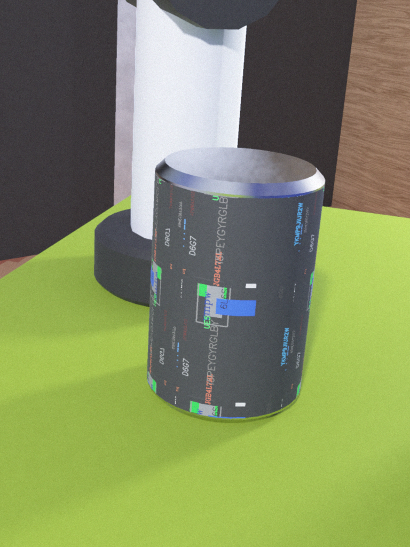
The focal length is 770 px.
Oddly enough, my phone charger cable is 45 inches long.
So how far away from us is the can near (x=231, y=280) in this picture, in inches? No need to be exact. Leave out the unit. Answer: 12
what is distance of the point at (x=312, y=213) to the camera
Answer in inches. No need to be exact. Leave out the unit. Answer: 13
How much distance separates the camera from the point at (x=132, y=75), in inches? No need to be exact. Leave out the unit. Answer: 101
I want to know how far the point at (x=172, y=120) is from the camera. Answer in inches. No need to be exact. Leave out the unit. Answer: 17
